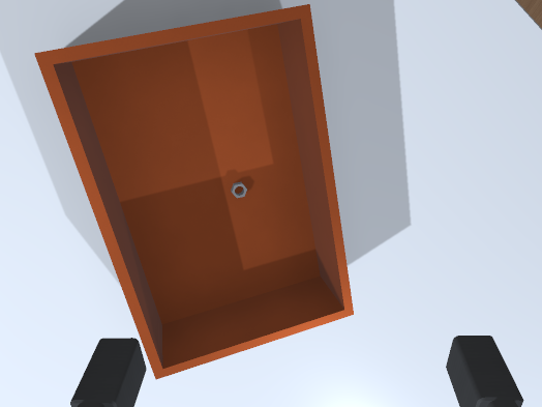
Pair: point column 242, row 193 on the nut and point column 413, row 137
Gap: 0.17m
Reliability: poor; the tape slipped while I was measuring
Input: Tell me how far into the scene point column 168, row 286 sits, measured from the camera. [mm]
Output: Roughly 328 mm from the viewpoint.
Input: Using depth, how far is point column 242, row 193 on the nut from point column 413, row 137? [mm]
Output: ~140 mm
